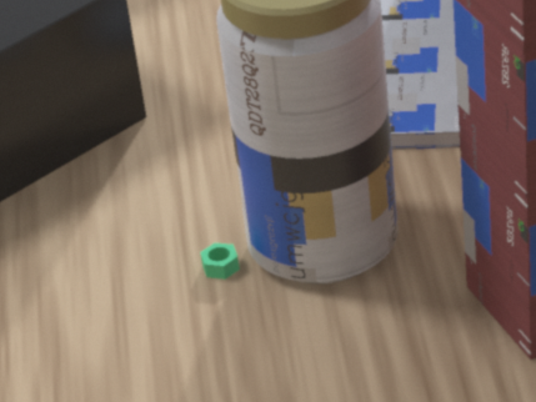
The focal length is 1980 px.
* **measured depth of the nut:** 36.2 inches
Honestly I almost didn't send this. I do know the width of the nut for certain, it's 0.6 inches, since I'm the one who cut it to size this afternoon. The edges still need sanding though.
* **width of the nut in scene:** 0.6 inches
